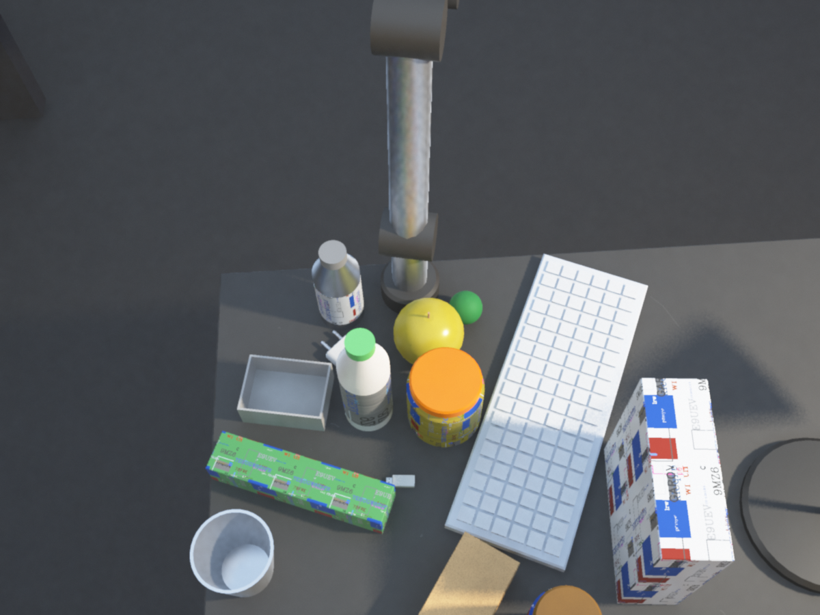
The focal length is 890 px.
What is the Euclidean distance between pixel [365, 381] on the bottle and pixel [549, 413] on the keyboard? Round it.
Around 23cm.
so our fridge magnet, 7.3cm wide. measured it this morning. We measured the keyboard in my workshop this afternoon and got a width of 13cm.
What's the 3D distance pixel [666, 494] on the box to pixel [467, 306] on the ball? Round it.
Around 35cm.
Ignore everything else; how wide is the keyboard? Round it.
13cm.
